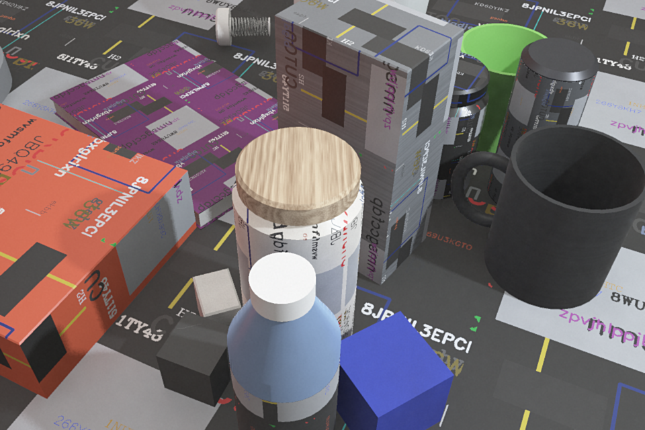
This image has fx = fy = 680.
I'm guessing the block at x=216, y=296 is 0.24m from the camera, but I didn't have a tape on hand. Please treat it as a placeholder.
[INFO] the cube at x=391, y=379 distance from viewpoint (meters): 0.382
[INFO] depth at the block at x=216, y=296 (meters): 0.441
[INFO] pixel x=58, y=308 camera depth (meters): 0.405
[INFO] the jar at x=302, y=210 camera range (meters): 0.335
